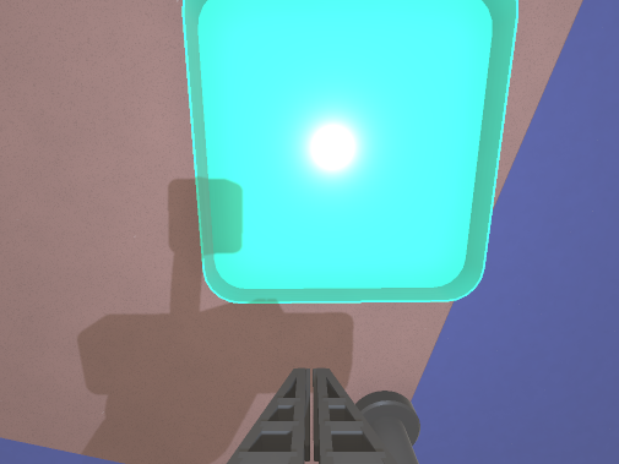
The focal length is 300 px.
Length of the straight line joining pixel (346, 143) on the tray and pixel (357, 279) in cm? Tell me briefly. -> Approximately 15.6cm.
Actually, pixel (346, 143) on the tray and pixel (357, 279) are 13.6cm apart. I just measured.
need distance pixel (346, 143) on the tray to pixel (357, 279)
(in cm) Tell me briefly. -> Straight line: 13.6cm.
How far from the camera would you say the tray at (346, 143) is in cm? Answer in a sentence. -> The camera is 28.2cm from the tray at (346, 143).
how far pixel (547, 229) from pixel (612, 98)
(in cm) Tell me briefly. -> Straight line: 48.8cm.
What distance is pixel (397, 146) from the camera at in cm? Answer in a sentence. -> It's 28.3cm away.
